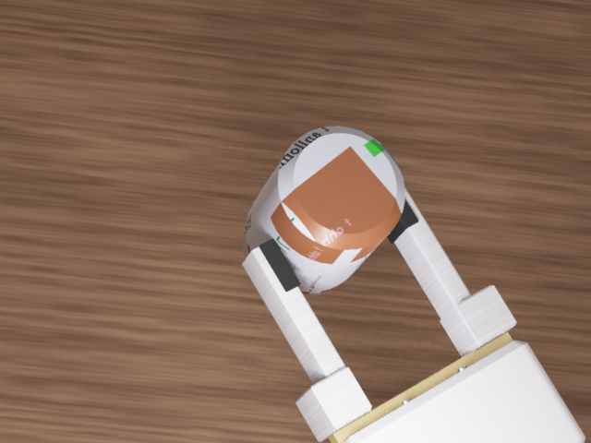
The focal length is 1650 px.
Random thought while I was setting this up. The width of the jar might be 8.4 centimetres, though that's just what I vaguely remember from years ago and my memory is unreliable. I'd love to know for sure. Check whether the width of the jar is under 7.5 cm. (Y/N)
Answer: Y
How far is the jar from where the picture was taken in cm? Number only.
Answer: 76.9
